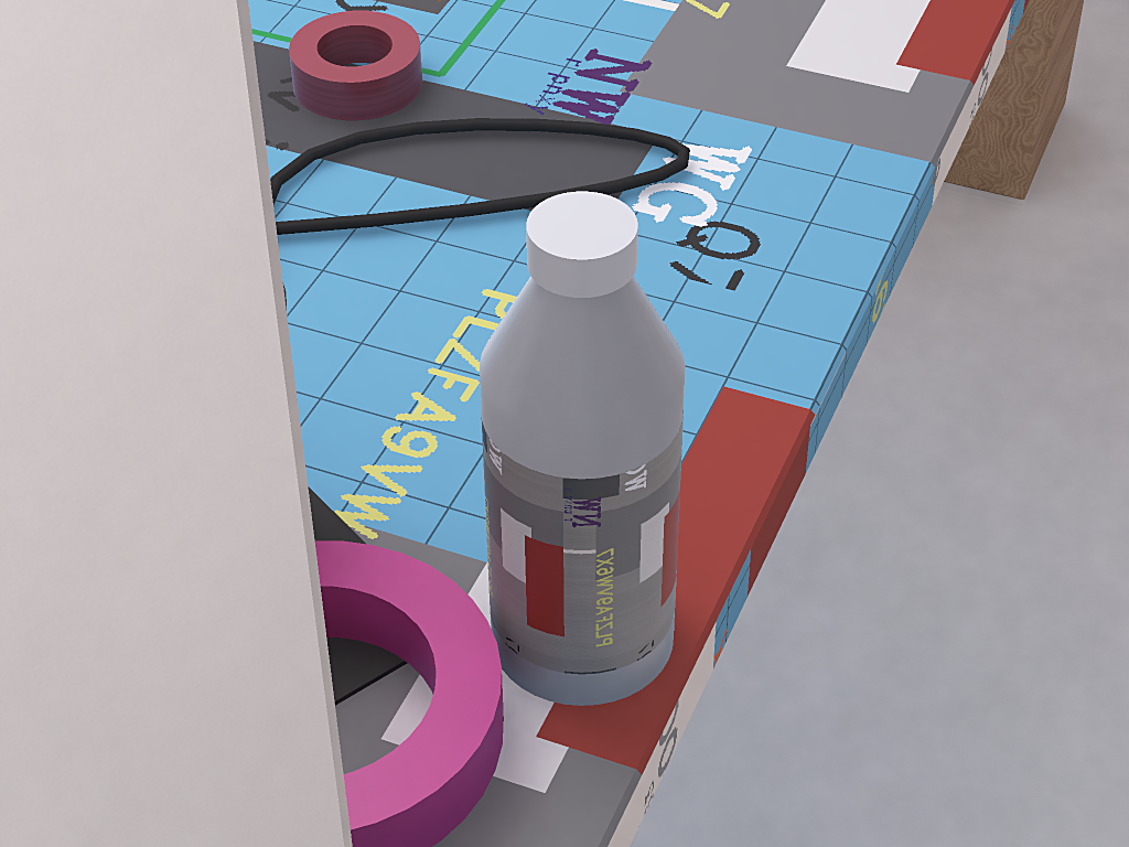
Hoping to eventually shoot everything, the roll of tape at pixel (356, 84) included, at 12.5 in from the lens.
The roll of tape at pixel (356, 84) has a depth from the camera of 34.8 in.
